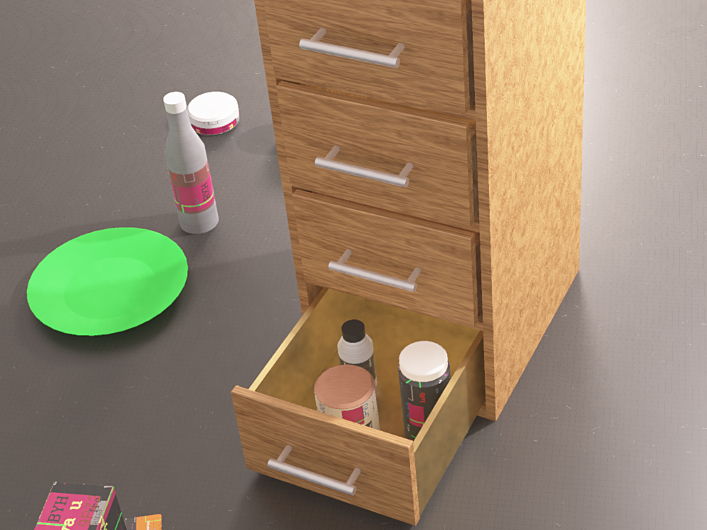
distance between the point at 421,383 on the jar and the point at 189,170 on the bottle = 2 feet
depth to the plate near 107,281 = 7 feet
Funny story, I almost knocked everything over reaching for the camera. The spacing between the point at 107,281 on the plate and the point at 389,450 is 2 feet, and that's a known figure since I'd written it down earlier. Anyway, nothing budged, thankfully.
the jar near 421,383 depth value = 5 feet
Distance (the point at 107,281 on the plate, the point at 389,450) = 2 feet
